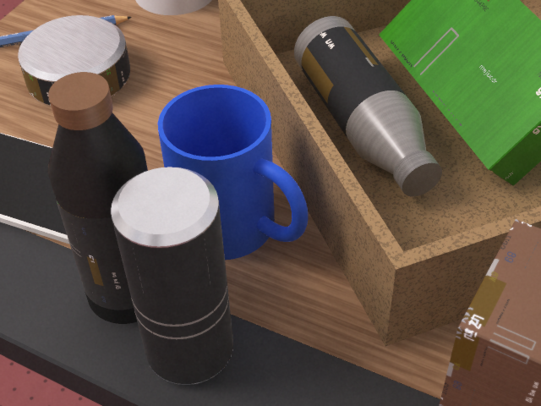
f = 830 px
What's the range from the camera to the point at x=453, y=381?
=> 35.9 cm
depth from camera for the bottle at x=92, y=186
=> 43.4 cm
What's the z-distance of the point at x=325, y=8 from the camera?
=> 68.4 cm
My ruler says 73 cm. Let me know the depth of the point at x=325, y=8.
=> 73 cm
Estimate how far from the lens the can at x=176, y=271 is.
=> 43.7 cm
